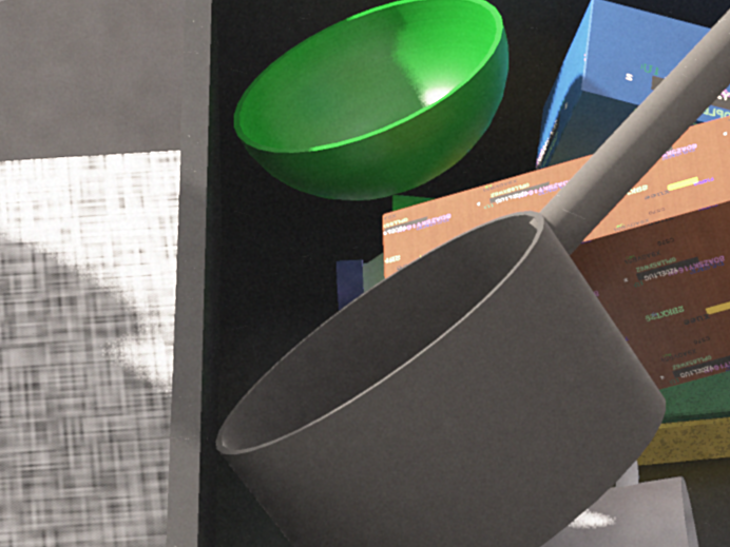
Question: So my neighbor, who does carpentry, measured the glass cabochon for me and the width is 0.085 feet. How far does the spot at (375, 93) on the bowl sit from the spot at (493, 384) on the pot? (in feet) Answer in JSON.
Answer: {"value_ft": 1.3}

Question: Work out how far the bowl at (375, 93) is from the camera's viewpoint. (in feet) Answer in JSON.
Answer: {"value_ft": 6.3}

